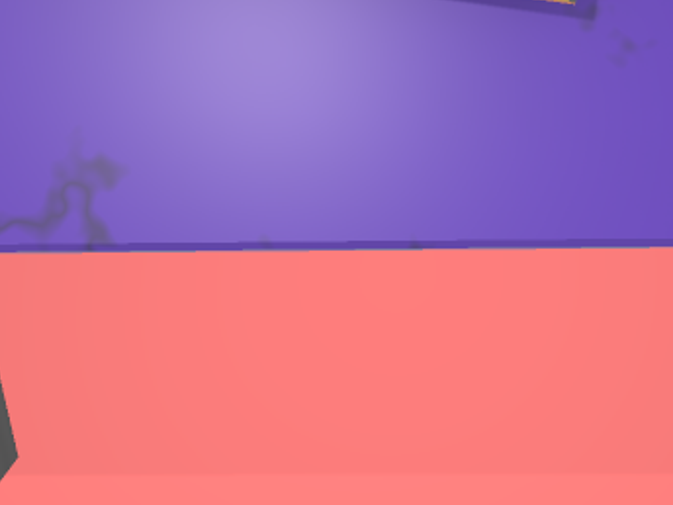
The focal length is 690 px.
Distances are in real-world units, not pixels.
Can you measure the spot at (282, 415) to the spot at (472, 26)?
0.678 m
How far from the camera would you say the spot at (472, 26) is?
0.173 m
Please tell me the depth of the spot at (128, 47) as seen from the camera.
0.184 m
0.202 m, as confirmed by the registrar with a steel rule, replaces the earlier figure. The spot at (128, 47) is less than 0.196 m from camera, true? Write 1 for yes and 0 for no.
0
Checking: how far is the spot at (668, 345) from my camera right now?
0.818 m
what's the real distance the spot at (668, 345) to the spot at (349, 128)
0.758 m
